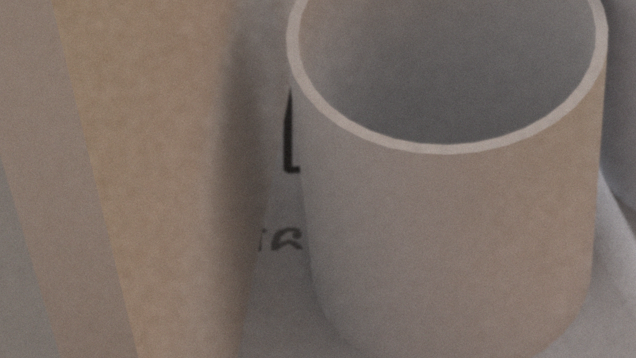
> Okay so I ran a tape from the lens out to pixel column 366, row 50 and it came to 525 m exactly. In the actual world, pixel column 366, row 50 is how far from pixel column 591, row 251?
approximately 82 mm
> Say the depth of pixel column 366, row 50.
525 m can't be right. It looks like about 525 mm.
